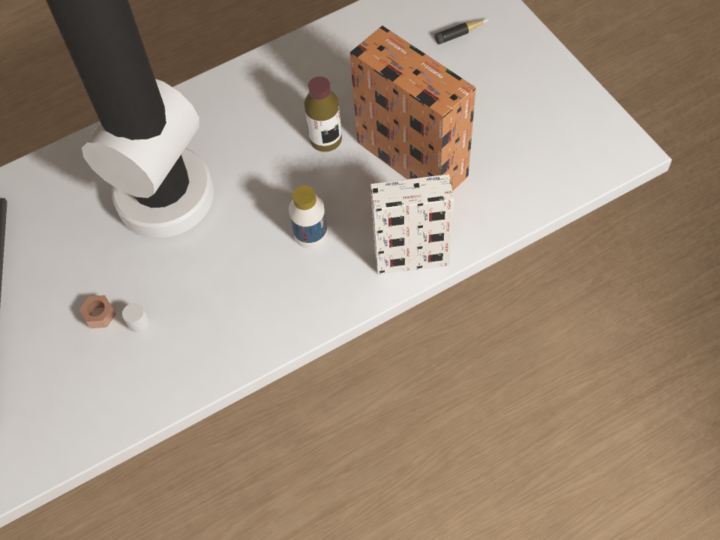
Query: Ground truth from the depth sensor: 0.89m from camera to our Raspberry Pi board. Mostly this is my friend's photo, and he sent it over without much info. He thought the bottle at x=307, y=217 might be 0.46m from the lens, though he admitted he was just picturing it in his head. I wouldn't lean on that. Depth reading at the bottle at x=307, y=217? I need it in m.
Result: 1.26 metres.
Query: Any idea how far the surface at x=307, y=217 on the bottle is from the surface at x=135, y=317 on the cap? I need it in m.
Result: 0.26 metres.
